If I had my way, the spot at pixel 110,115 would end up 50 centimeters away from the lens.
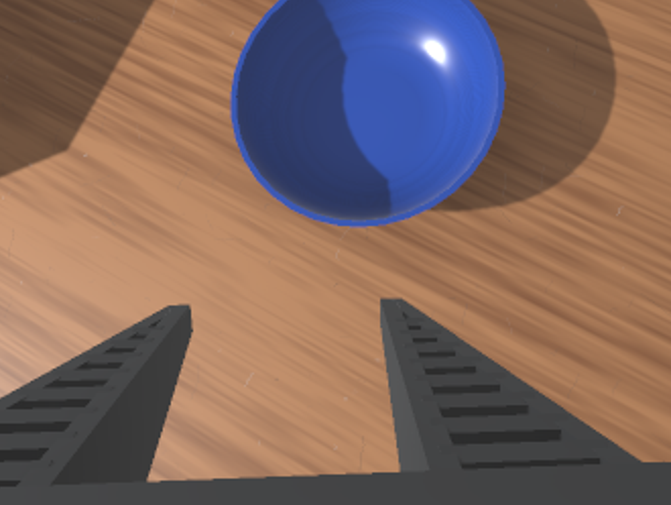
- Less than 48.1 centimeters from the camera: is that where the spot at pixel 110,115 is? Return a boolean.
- True
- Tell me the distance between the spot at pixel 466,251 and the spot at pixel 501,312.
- 3.5 centimeters
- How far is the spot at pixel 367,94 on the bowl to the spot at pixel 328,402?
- 16.4 centimeters
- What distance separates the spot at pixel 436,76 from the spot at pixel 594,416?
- 18.9 centimeters
